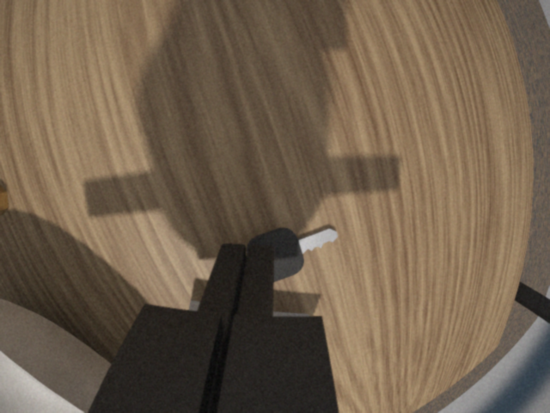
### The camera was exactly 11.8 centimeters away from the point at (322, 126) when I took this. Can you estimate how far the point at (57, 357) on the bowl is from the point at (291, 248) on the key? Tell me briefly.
Straight line: 13.6 centimeters.

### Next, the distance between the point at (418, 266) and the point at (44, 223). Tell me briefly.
25.1 centimeters

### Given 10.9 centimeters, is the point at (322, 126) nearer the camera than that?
No

